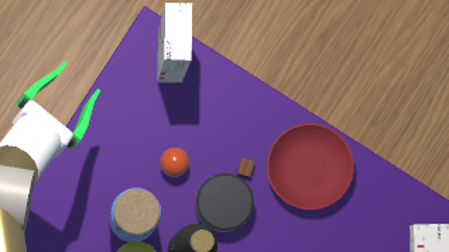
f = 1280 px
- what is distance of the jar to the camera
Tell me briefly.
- I'd estimate 5.8 ft.
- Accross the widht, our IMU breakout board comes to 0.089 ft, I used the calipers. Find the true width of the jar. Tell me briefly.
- It's about 0.2 ft across.
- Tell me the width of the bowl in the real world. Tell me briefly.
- That'd be about 0.4 ft.
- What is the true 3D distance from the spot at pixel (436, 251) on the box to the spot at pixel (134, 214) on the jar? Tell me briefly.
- About 1.5 ft.
